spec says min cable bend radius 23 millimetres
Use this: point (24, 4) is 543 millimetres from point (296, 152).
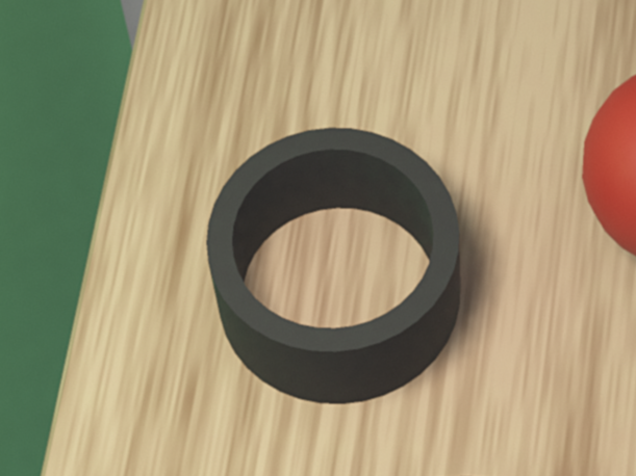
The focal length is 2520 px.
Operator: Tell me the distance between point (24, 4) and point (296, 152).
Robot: 543 millimetres
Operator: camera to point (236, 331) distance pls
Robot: 954 millimetres
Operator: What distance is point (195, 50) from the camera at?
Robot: 1049 millimetres
